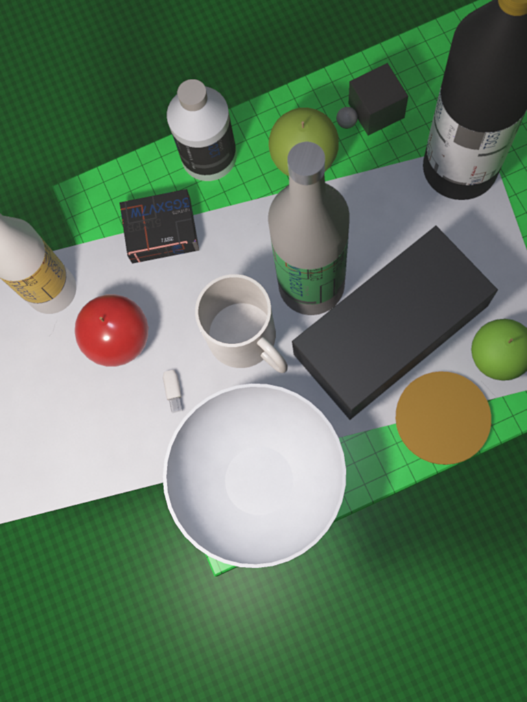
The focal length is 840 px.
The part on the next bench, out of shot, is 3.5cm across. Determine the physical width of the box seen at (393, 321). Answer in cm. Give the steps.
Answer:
Depth ≈ 89.3 cm
Opposite edges: (363, 283), (425, 357)
Apparent span = √((425 - 363)² + (357 - 283)²) = 97 px
Actual span = depth × apparent span / focal length = 89.3 × 97 / 840 = 10.3 cm
